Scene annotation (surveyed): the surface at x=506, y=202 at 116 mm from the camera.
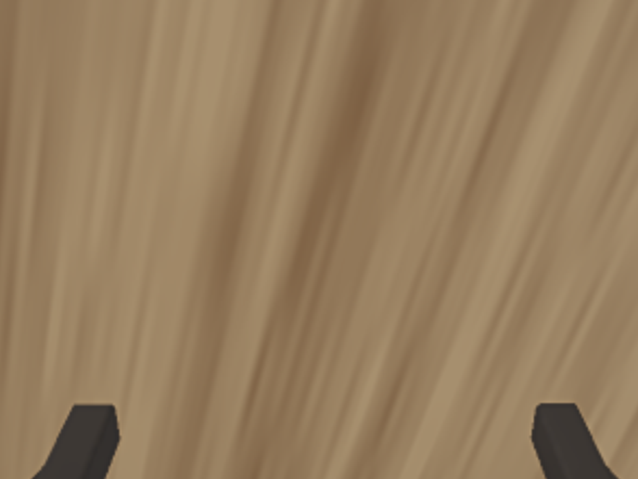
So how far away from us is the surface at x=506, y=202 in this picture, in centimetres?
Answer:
11.6 centimeters
